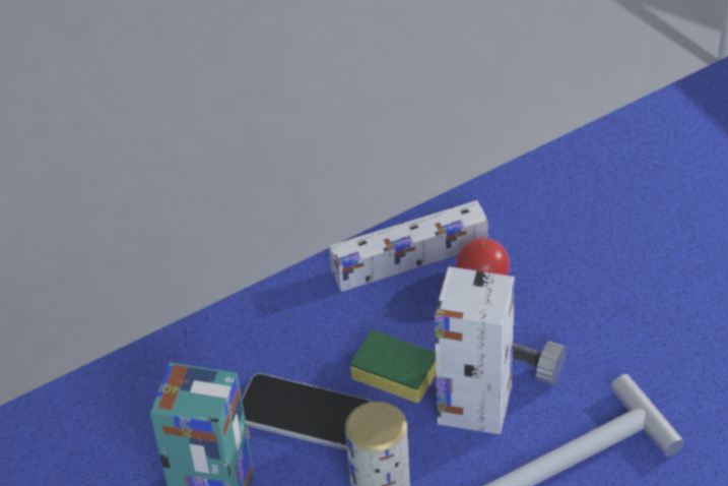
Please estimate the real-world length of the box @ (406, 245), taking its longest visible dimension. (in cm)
20
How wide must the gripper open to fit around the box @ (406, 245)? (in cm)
6
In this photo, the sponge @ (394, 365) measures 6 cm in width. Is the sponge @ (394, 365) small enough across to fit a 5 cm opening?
no
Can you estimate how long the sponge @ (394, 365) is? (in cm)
9
